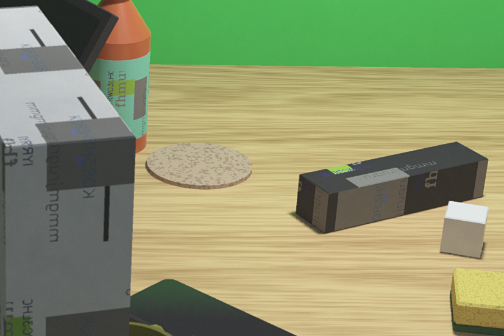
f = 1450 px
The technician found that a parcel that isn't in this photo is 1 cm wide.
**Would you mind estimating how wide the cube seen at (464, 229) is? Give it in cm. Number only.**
3

